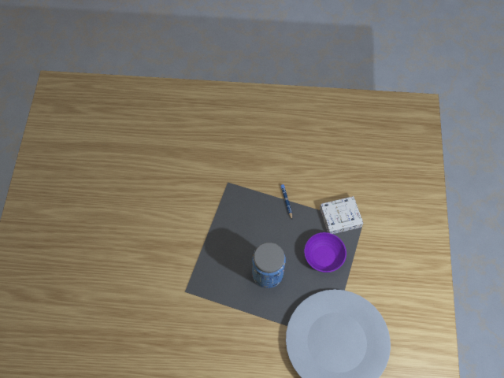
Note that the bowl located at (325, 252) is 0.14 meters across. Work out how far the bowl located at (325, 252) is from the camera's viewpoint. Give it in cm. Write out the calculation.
Actual size ≈ 14.0 cm (your figure)
Edge pixels: (305, 252), (346, 252)
Size in pixels = 346 - 305 = 41 px
Focal length ≈ 610 px
Depth = focal length · actual size / size in pixels = 610 · 14.0 / 41 = 208.3 cm
